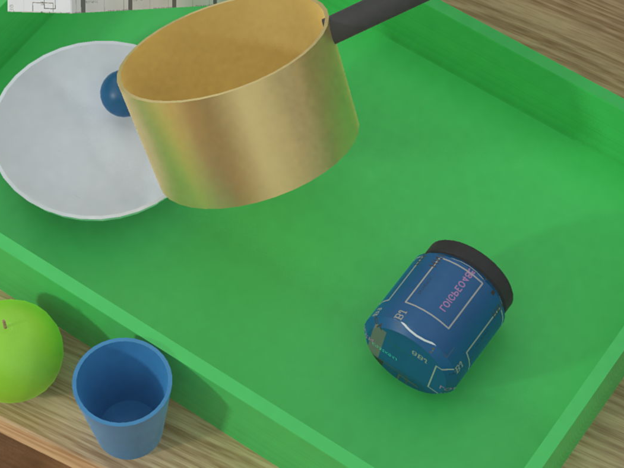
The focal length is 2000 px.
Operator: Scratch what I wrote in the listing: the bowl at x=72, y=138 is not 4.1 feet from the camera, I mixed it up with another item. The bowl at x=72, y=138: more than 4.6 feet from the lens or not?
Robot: Yes
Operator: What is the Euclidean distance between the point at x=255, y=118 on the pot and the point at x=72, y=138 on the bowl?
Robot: Looks like 0.9 feet.
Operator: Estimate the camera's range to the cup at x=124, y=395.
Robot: About 5.1 feet from the camera.
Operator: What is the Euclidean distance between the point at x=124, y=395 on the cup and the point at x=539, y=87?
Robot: Around 1.4 feet.
